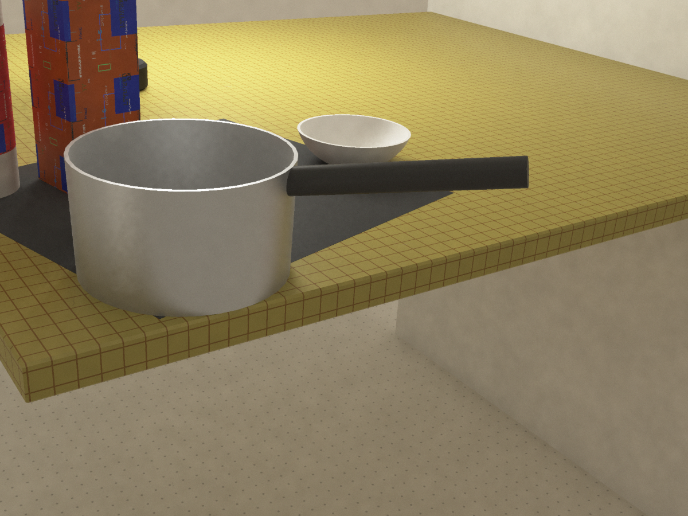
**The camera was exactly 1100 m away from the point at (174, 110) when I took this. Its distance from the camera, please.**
1100 m can't be right. It looks like about 1083 millimeters.

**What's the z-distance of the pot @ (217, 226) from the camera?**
588 millimeters

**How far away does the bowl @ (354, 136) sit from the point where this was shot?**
980 millimeters

